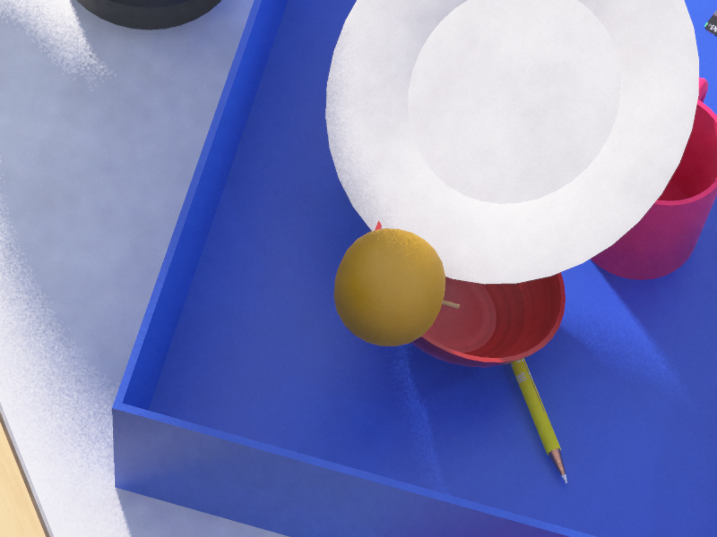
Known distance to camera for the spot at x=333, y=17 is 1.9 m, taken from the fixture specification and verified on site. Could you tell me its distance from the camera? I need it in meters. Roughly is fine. 1.9 m
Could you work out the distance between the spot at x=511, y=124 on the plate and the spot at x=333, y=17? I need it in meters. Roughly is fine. About 0.2 m
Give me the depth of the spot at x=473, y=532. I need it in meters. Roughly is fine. About 1.6 m
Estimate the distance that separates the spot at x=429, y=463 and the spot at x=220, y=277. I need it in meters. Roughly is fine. About 0.2 m
